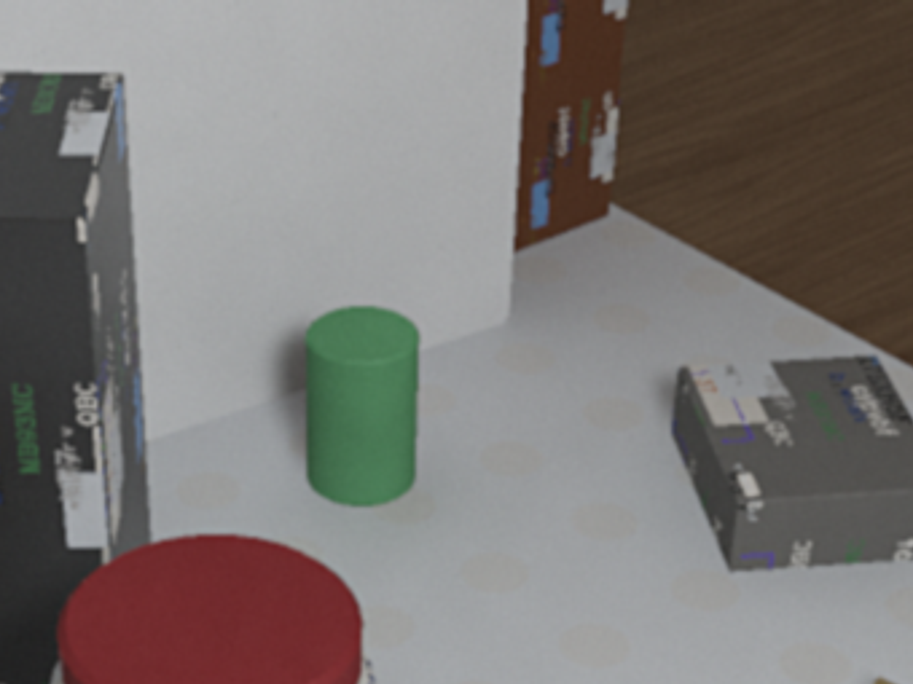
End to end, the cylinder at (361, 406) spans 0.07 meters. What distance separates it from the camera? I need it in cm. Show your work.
Actual span = 7.0 cm (your figure)
Edges: (362, 307), (362, 505)
Span in the image = 505 − 307 = 198 px
Focal length ≈ 2280 px
Distance from the camera = focal length × actual span ÷ span in the image = 2280 × 7.0 ÷ 198 = 80.6 cm
